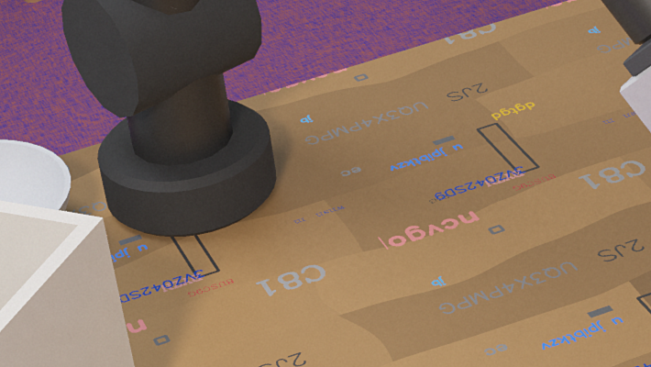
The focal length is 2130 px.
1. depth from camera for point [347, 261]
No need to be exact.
1.09 m
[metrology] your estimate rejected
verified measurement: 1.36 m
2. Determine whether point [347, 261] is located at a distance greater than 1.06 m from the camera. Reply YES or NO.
YES
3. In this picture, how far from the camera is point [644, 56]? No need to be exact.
0.83 m
